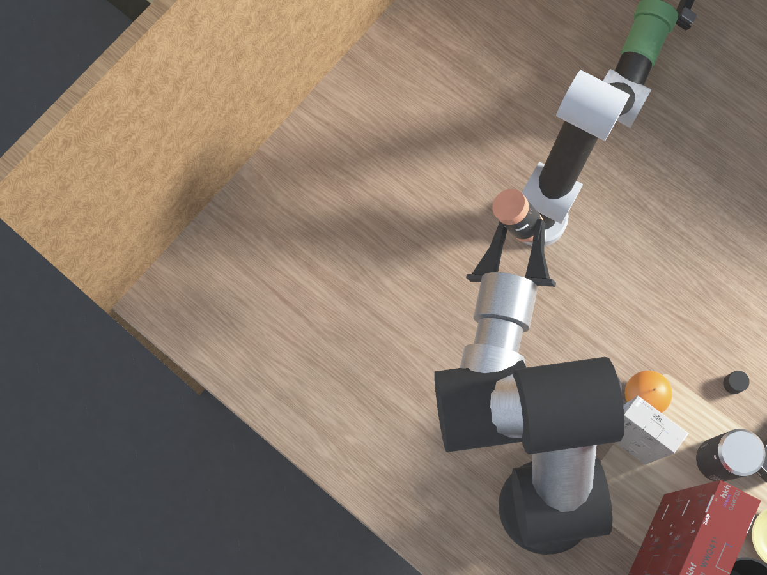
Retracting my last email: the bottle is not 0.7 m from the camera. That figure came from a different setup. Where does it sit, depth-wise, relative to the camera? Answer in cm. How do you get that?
Physical size ~ 4.4 cm
Edges: (506, 228), (531, 205)
Size in the image = sqrt((531 - 506)**2 + (228 - 205)**2) = 34 px
Focal length ~ 1090 px
Depth = focal length * physical size / size in the image = 1090 * 4.4 / 34 = 141.1 cm
